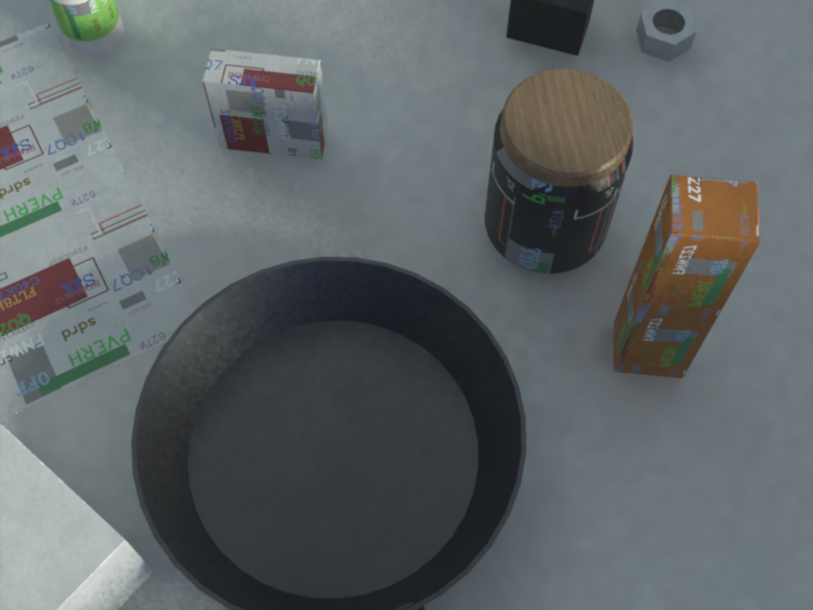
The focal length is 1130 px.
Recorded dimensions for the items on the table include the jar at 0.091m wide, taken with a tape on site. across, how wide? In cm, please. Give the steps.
True span = 9.1 cm, as given
So the width is 9.1 cm.
